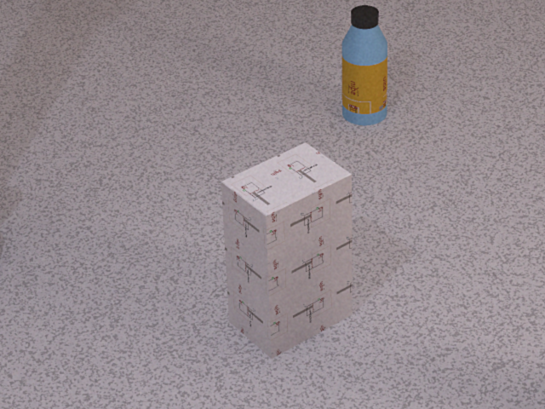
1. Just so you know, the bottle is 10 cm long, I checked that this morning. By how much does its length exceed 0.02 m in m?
0.08
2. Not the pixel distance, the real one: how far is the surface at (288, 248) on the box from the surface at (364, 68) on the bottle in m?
0.27
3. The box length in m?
0.13
